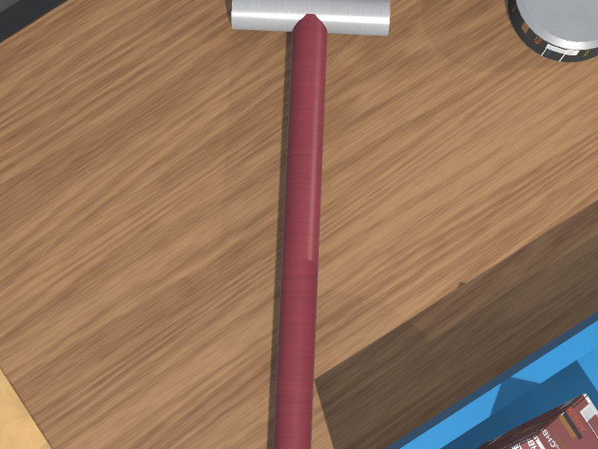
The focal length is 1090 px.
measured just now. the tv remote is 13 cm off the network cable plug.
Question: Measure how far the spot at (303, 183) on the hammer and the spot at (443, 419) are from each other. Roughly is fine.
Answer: 18 cm.

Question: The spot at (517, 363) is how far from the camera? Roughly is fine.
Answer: 73 cm.

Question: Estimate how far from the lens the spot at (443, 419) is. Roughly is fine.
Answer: 67 cm.

